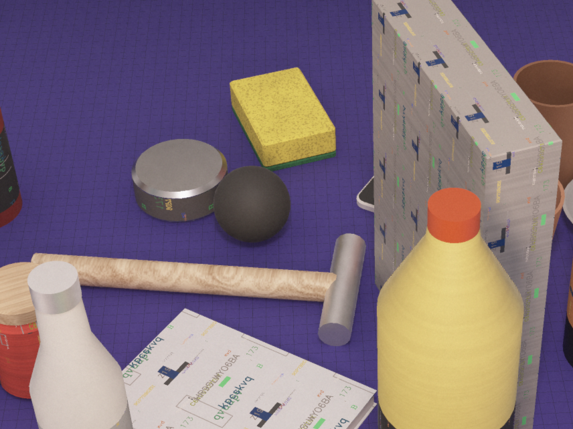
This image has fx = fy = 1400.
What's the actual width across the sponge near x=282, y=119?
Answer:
8.1 cm
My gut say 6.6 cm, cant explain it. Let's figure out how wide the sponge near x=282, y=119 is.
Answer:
8.1 cm
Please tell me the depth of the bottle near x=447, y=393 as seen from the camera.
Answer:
82.4 cm
